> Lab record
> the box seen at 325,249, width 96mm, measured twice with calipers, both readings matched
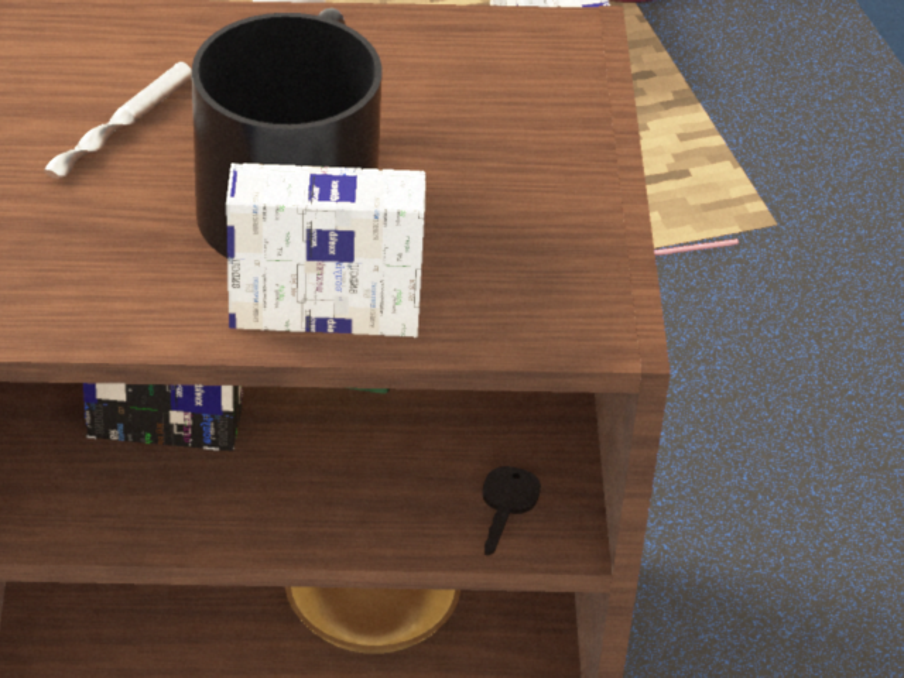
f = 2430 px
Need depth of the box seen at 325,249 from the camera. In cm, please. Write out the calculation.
Real size ≈ 9.6 cm (given)
Opposite edges: (228, 245), (422, 254)
Size in the image = √((422 − 228)² + (254 − 245)²) = 194 px
Depth = focal length × real size / size in the image = 2430 × 9.6 / 194 = 120.2 cm
